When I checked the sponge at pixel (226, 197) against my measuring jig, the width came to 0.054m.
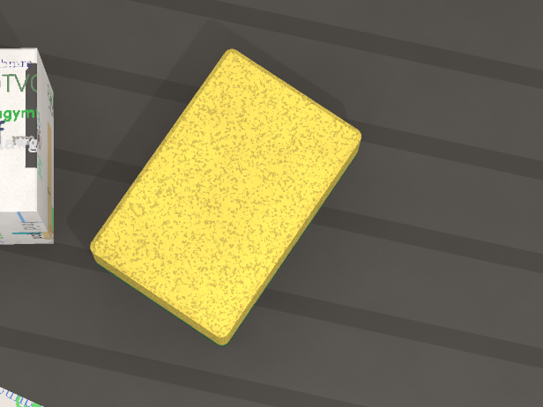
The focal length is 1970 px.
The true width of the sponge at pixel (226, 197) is 0.054m.
